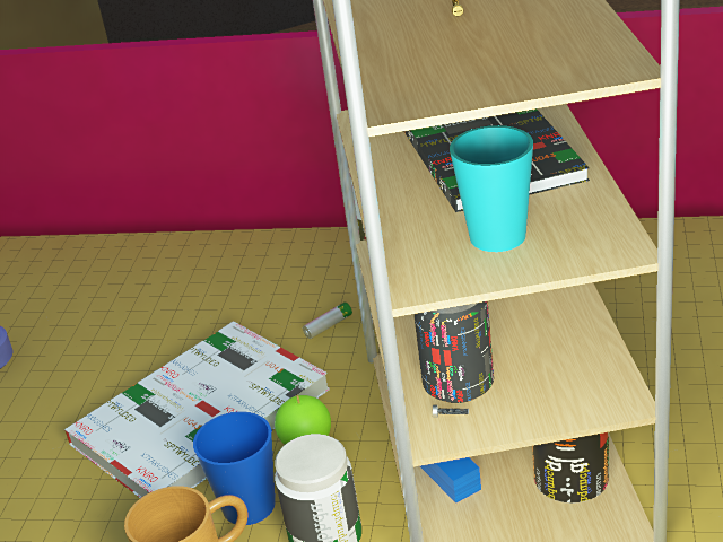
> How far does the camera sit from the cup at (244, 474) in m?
around 1.169 m
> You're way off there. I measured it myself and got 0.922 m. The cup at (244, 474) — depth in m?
0.922 m
